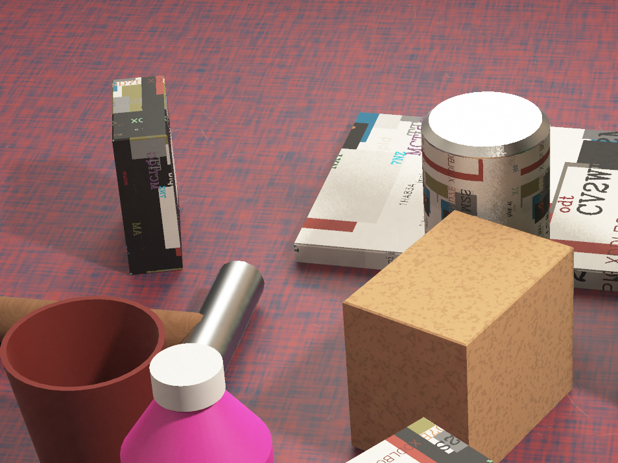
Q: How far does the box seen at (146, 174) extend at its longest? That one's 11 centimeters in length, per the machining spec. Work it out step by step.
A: Real span: about 11.0 cm (your figure)
So the length is 11.0 cm.
